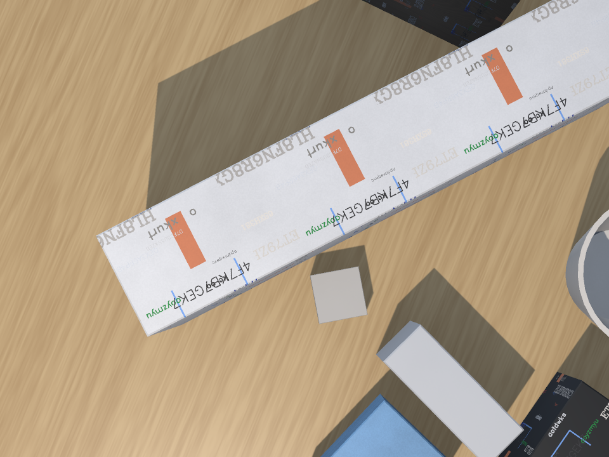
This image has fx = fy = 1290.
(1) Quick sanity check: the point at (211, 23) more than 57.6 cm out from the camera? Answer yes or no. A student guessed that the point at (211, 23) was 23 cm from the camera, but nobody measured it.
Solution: Yes
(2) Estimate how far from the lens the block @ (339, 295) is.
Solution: 77.8 cm
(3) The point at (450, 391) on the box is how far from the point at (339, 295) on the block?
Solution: 9.3 cm
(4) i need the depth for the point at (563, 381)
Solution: 77.4 cm
